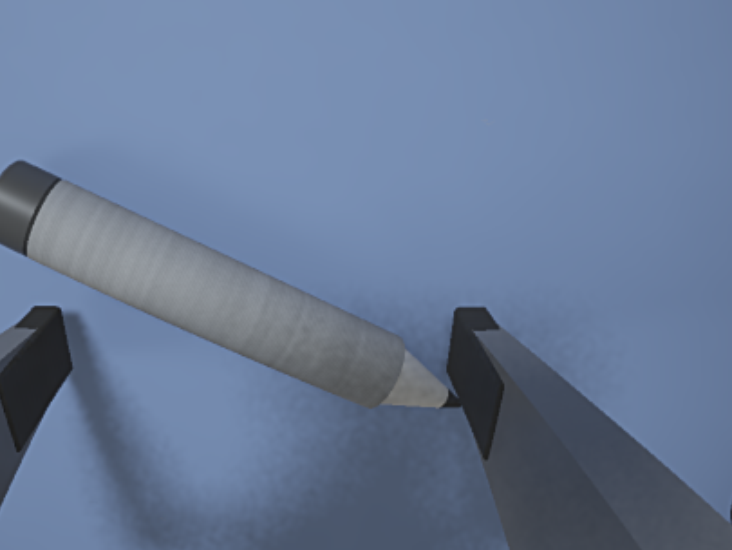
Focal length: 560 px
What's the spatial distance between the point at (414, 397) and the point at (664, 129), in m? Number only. 0.095
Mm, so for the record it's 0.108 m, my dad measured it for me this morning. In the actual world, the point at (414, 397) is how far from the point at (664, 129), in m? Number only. 0.108
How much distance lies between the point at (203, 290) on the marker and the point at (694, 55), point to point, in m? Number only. 0.155
